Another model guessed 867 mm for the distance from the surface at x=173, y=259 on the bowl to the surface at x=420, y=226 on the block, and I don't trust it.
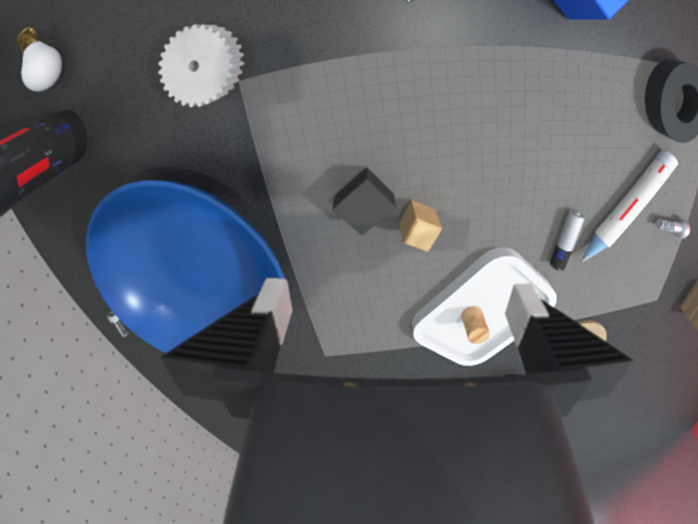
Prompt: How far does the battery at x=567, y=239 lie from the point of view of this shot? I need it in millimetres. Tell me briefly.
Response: Depth: 225 mm.

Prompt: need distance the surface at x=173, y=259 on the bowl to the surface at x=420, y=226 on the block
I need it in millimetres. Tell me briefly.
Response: Around 199 mm, point to point.

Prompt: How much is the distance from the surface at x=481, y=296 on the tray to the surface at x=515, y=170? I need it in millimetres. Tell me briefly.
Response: About 112 mm apart.

